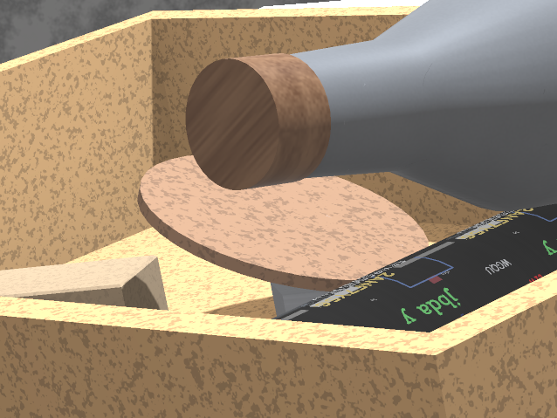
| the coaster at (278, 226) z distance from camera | 887 mm. |
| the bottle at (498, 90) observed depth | 711 mm. |
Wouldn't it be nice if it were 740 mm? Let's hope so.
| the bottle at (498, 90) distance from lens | 711 mm. |
